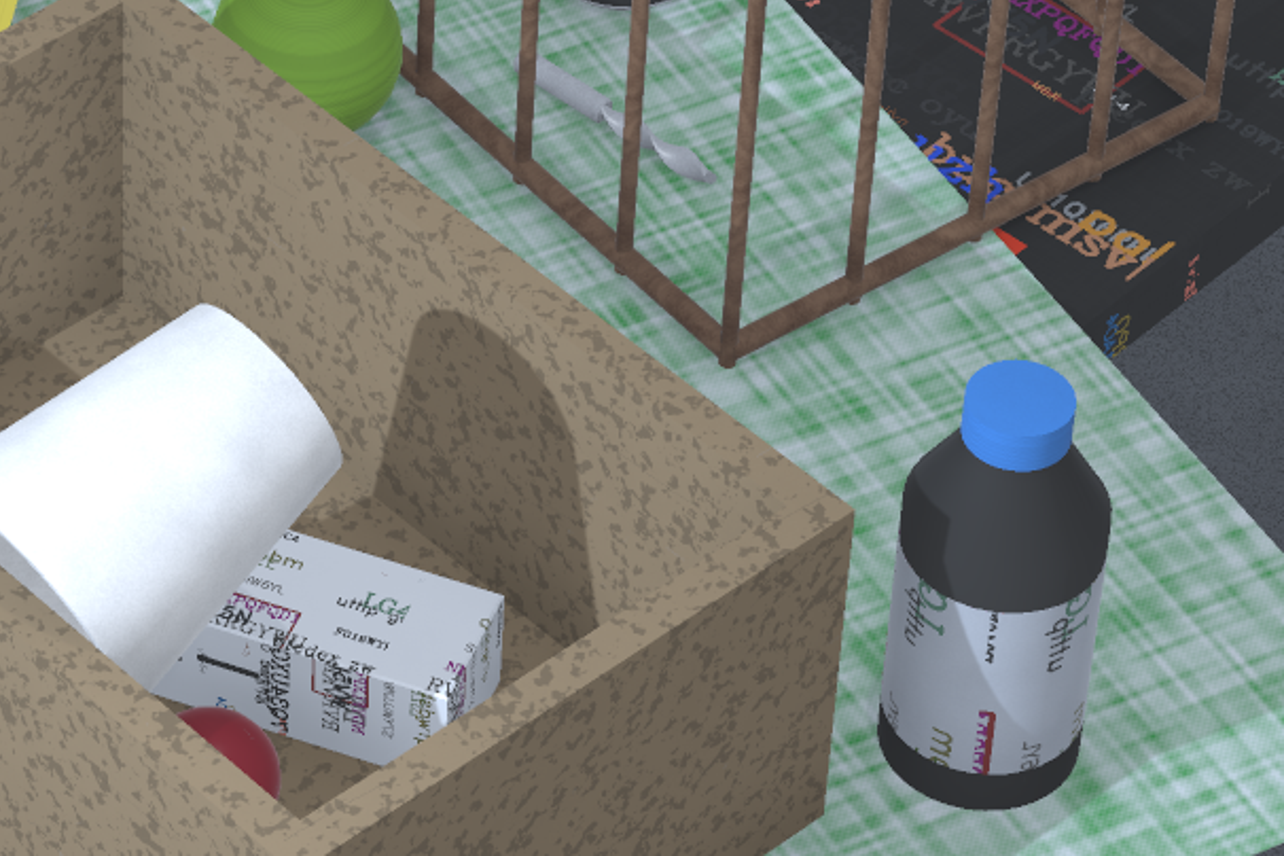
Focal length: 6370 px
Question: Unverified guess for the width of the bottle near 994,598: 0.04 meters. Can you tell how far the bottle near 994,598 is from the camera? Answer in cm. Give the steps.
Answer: Actual span ≈ 5.6 cm
Opposite edges: (895, 572), (1099, 597)
Span in the image = √((1099 − 895)² + (597 − 572)²) = 206 px
Depth = focal length × actual span ÷ span in the image = 6370 × 5.6 ÷ 206 = 173.2 cm
